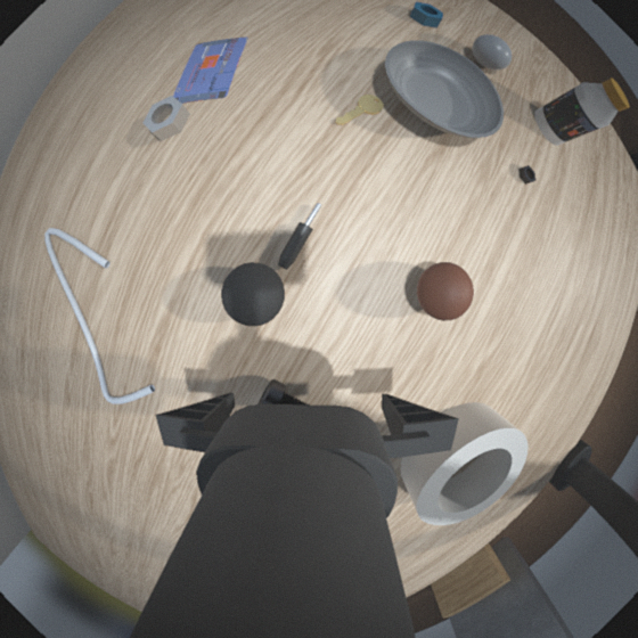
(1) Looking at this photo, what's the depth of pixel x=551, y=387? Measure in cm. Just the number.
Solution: 20.4
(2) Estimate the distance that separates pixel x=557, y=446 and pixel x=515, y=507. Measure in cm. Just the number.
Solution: 11.7
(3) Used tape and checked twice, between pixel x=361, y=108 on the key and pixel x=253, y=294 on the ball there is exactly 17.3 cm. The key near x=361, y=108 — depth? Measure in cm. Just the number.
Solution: 16.2
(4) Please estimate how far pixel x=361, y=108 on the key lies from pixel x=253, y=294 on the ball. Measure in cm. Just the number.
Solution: 17.3
